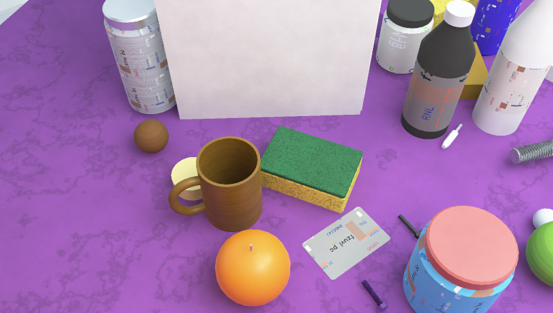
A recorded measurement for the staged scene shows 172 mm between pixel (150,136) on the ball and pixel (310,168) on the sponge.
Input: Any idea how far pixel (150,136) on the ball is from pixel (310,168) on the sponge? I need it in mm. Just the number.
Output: 172
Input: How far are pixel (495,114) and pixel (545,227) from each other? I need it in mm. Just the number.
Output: 153
